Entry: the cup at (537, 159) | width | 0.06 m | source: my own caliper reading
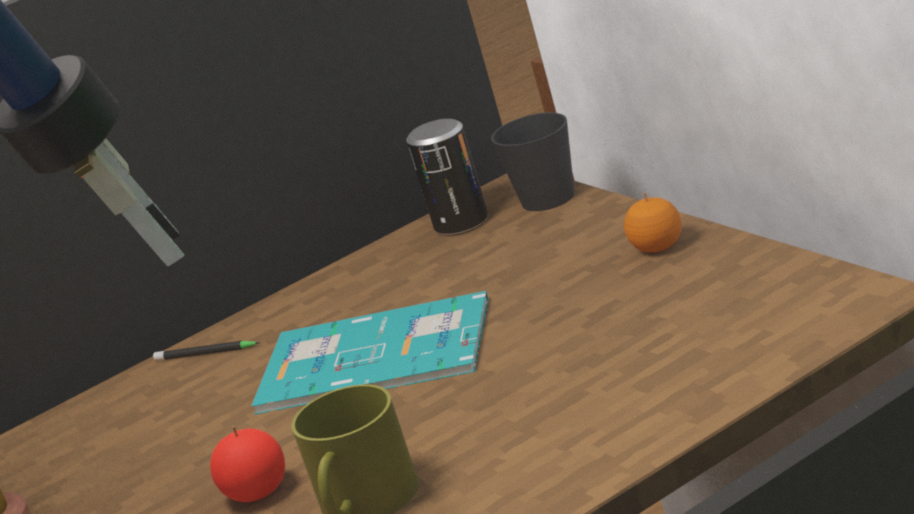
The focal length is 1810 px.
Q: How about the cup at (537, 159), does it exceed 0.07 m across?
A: no
